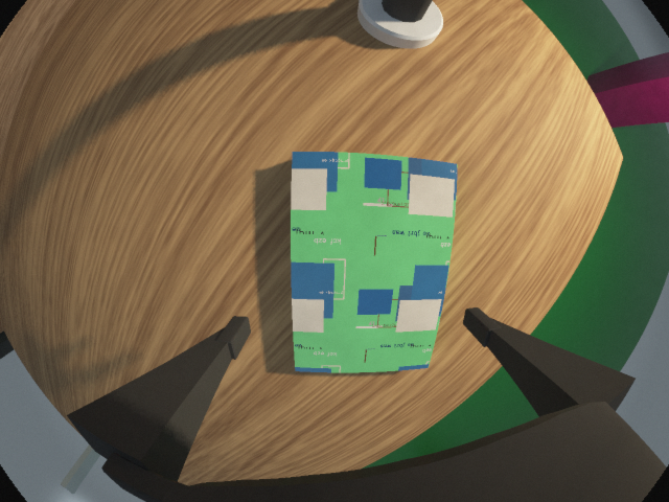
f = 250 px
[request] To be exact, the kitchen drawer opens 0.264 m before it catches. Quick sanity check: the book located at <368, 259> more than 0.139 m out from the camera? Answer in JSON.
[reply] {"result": true}
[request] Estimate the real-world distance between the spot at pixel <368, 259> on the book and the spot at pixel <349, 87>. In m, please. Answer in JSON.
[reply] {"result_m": 0.161}
